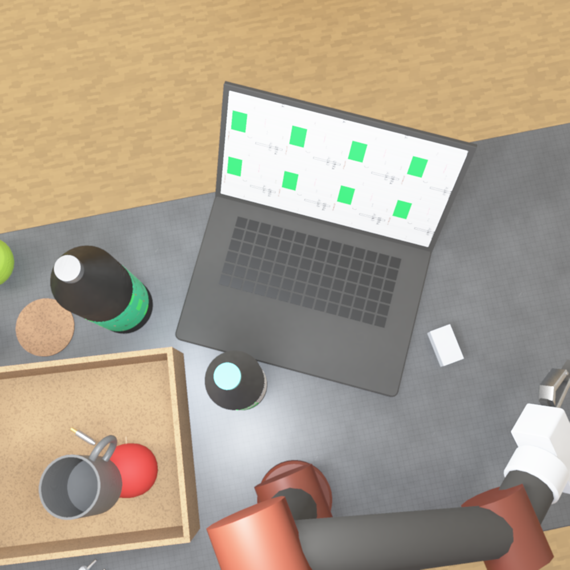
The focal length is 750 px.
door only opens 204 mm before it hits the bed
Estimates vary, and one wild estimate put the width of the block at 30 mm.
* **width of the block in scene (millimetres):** 36
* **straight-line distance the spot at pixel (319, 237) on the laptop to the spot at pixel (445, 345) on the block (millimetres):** 253
